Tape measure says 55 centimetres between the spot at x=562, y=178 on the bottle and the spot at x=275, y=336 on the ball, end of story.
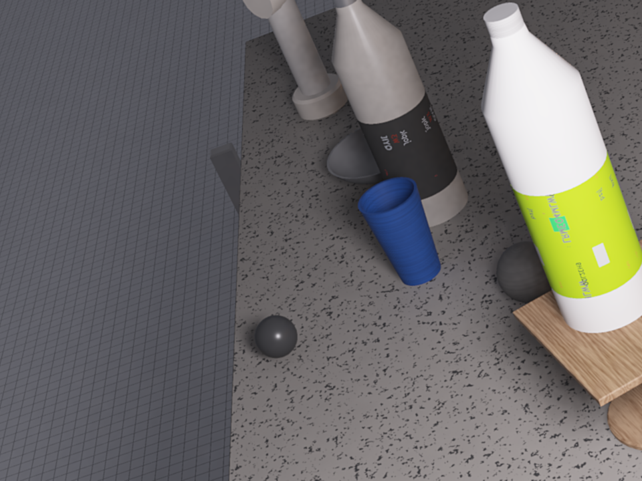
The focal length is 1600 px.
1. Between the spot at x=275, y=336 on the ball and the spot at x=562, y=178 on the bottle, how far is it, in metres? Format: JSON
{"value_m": 0.55}
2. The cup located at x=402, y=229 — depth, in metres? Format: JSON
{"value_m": 1.82}
